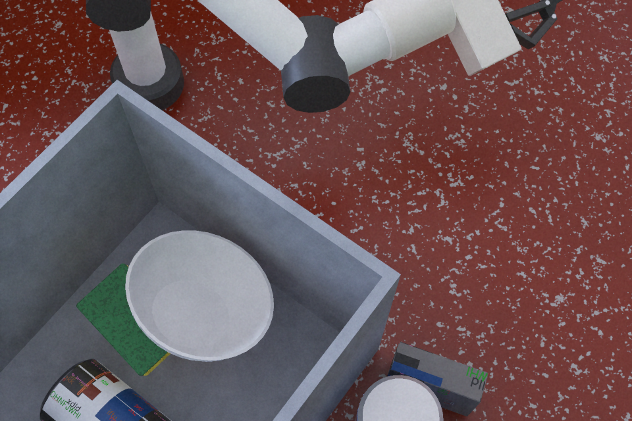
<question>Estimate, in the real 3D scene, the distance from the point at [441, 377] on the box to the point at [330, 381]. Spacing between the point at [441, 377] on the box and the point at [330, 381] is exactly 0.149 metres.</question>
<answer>0.149 metres.</answer>
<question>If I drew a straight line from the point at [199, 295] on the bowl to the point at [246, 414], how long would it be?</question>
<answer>~0.132 metres.</answer>
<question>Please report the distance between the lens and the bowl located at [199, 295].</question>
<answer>~0.765 metres.</answer>
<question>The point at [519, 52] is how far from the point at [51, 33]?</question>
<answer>~0.574 metres.</answer>
